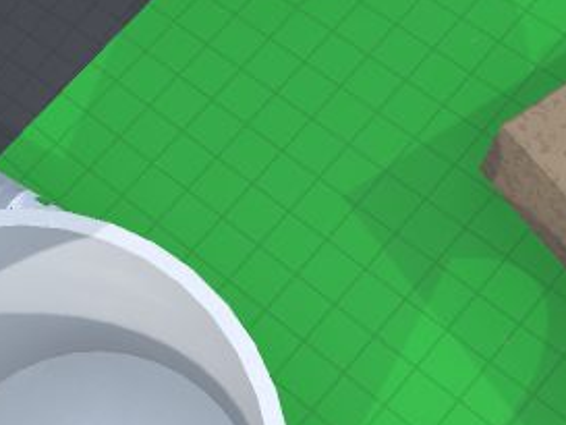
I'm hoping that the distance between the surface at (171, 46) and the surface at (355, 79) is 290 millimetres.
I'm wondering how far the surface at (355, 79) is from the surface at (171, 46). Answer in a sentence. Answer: That's roughly 52 millimetres.
